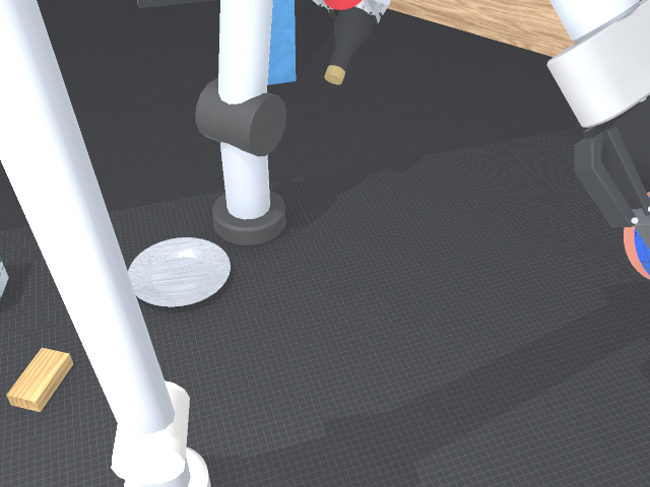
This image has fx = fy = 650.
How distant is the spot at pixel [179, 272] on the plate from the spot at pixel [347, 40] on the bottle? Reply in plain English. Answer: Measured point to point, the spot at pixel [347, 40] on the bottle and the spot at pixel [179, 272] on the plate are 453 millimetres apart.
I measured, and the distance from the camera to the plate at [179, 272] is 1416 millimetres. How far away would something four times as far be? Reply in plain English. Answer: Going by the figure you gave, it's 5664 millimetres.
